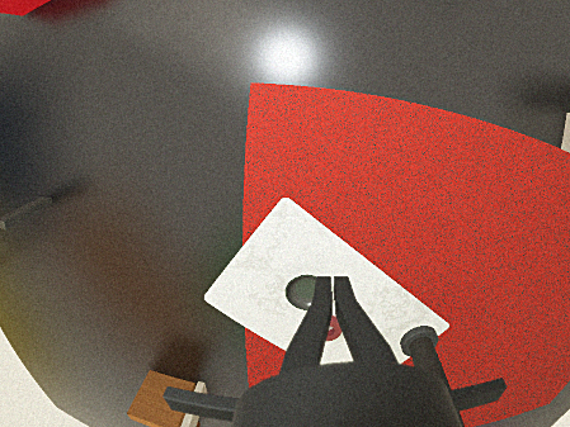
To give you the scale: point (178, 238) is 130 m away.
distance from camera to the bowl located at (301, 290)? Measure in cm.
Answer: 51.8 cm.
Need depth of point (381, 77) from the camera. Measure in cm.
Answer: 97 cm.
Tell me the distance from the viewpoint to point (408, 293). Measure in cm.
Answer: 50 cm.
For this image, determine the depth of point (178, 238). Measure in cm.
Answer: 130 m can't be right. It looks like about 133.5 cm.
